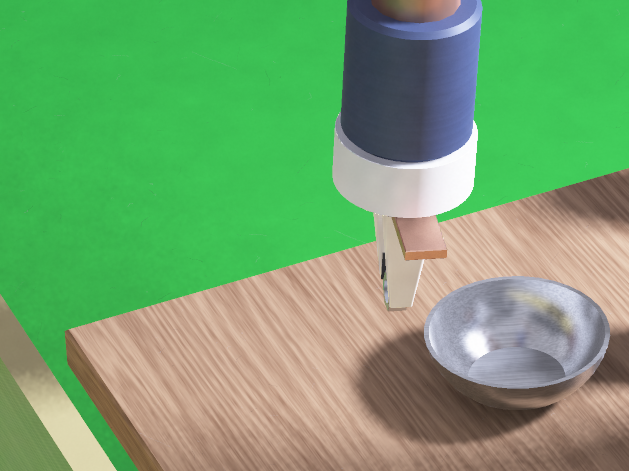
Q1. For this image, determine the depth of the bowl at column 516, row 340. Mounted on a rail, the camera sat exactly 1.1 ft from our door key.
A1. 7.5 ft

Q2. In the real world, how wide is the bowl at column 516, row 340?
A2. 0.4 ft

